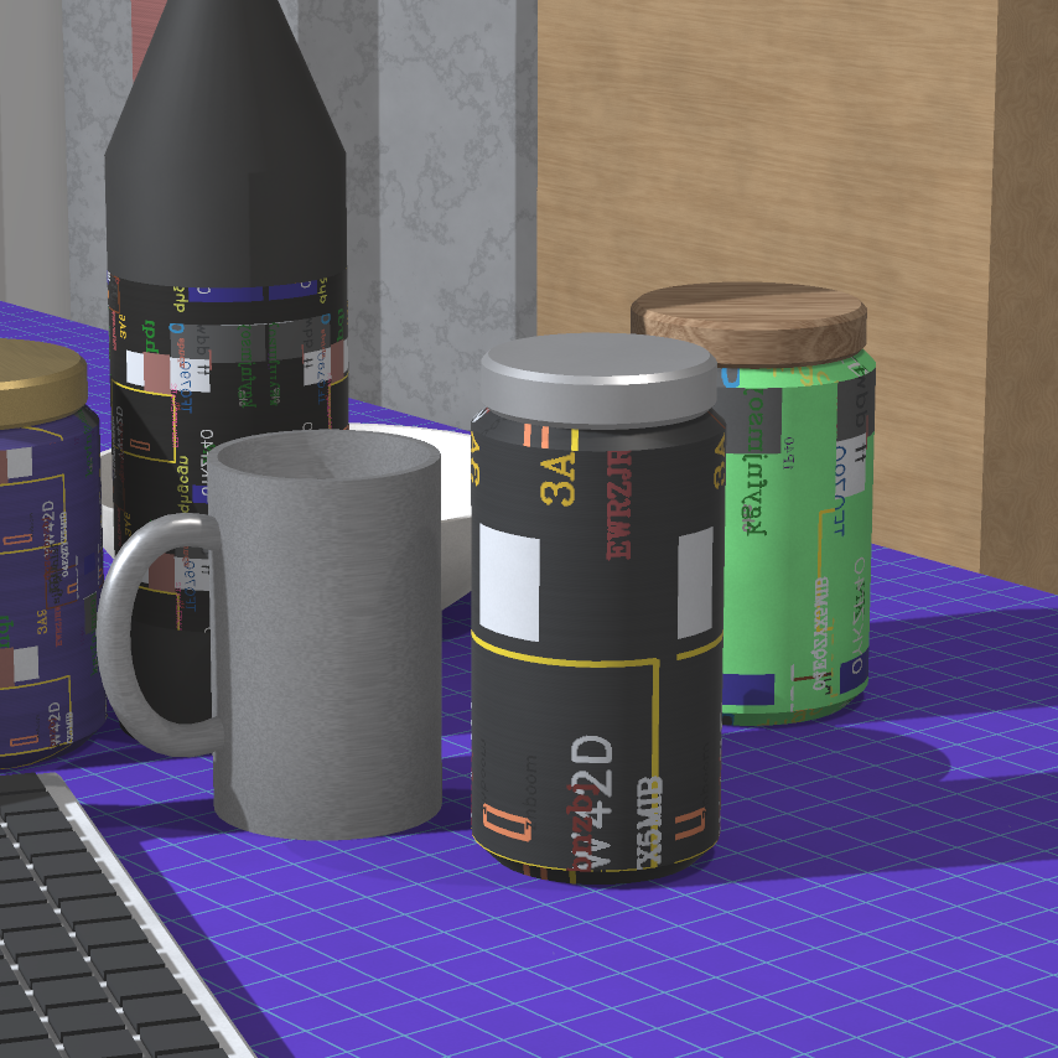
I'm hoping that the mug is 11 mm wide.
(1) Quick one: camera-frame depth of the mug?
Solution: 1079 mm
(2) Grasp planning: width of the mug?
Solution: 101 mm
